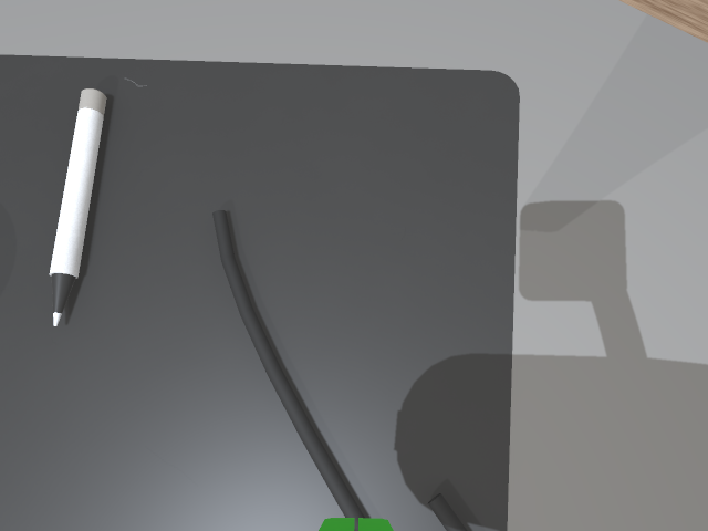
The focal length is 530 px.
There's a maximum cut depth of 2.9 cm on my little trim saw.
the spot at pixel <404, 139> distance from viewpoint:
26.4 cm.
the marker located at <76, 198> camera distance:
26 cm.
